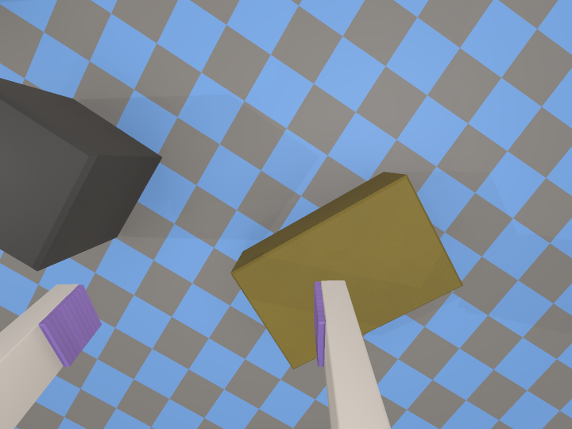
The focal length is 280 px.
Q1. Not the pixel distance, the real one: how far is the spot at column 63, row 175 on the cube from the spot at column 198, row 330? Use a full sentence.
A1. The distance from the spot at column 63, row 175 on the cube to the spot at column 198, row 330 is 10.1 centimeters.

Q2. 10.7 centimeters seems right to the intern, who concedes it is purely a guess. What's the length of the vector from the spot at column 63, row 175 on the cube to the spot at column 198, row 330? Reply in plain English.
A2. Straight-line distance, the spot at column 63, row 175 on the cube to the spot at column 198, row 330: 10.1 centimeters.

